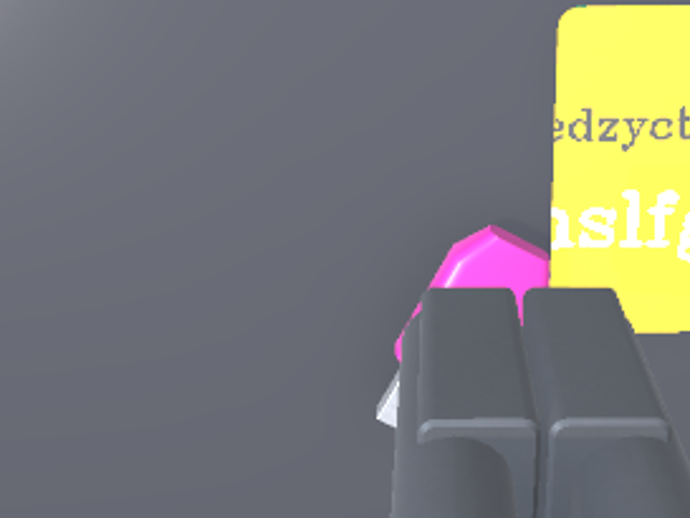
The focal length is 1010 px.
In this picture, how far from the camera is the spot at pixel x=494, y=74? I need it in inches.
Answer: 6
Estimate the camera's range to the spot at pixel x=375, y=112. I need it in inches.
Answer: 6.2
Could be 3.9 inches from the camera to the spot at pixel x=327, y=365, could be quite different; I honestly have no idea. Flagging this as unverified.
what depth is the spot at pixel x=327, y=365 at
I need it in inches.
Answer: 6.8
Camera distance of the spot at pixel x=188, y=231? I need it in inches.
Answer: 6.6
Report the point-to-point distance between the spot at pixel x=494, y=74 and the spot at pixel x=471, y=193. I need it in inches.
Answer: 0.8
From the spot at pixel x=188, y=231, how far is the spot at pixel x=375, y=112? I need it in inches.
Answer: 1.4
